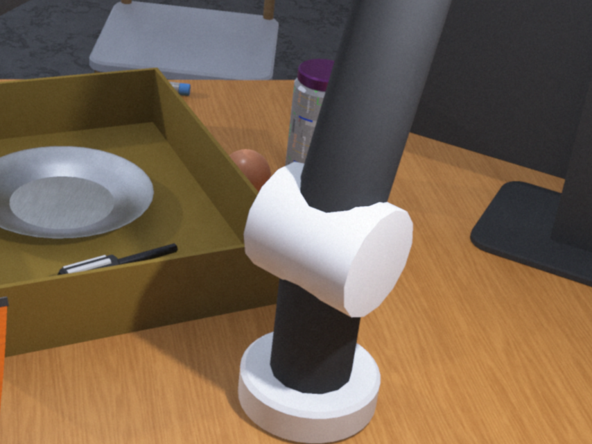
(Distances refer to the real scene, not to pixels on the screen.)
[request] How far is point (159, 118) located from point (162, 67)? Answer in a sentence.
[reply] A straight line from point (159, 118) to point (162, 67) would be 1.307 m long.
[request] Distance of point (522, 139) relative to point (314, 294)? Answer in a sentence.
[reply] From point (314, 294) to point (522, 139) it is 0.446 m.
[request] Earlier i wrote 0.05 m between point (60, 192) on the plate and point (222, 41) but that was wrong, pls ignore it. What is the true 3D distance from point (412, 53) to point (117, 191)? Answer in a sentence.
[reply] As the crow flies, point (412, 53) to point (117, 191) is 0.511 m.
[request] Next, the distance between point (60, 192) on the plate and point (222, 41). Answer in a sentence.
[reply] Point (60, 192) on the plate and point (222, 41) are 1.655 m apart.
